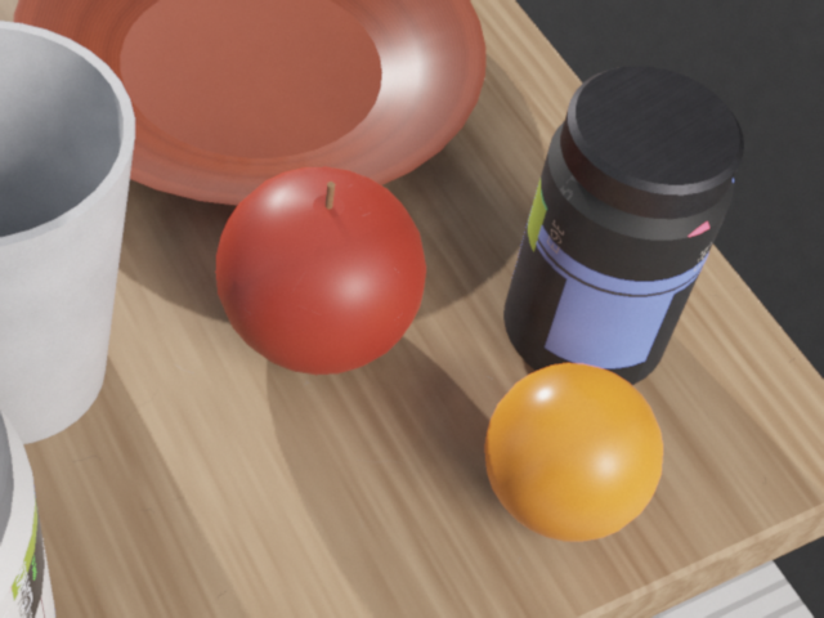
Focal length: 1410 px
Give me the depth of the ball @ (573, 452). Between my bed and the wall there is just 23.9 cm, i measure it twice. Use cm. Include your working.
Actual size ~ 5.4 cm
Edge pixels: (511, 390), (636, 514)
Apparent size = sqrt((636 - 511)**2 + (514 - 390)**2) = 176 px
Depth = focal length * actual size / apparent size = 1410 * 5.4 / 176 = 43.3 cm
